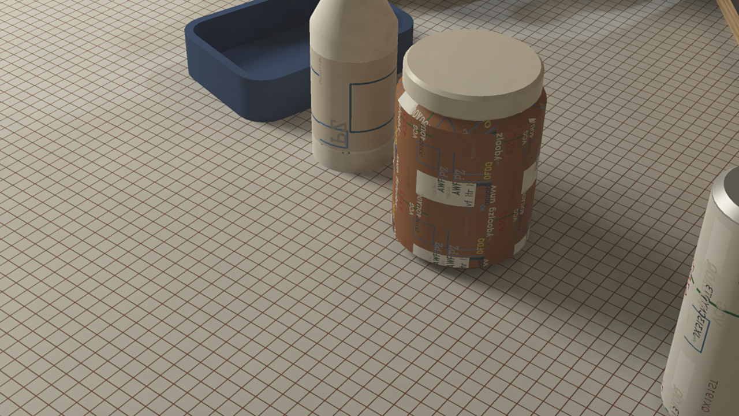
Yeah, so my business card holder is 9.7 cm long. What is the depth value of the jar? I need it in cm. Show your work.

Physical size ≈ 13.5 cm
Edges: (448, 267), (480, 30)
Size in the image = √((480 − 448)² + (267 − 30)²) = 239 px
Focal length ≈ 1080 px
Distance = focal length × physical size ÷ size in the image = 1080 × 13.5 ÷ 239 = 61.0 cm
